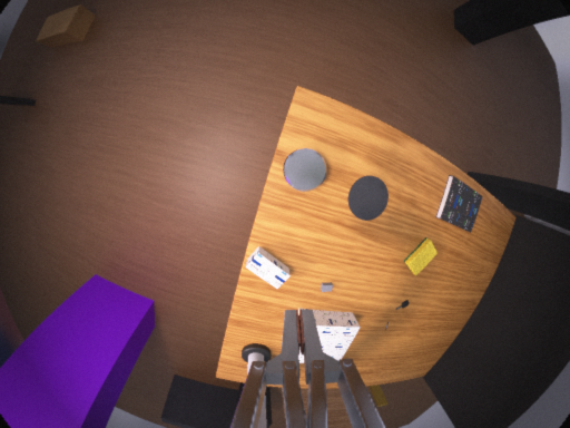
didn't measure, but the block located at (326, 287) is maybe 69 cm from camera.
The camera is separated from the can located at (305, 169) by 40.8 cm.
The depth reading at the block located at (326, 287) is 50.3 cm.
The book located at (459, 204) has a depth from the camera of 48.2 cm.
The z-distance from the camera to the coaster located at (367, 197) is 46.6 cm.
